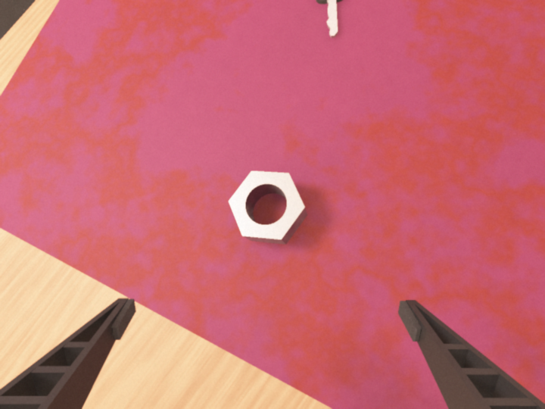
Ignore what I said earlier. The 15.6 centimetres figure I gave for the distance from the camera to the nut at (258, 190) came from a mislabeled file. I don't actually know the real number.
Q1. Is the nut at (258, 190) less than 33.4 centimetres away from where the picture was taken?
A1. yes

